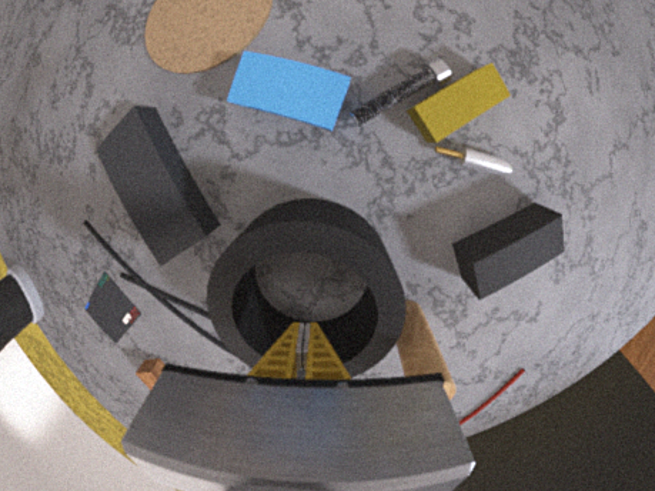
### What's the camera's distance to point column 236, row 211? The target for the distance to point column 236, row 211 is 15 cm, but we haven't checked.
about 15.9 cm

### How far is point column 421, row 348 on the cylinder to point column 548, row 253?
about 10.5 cm

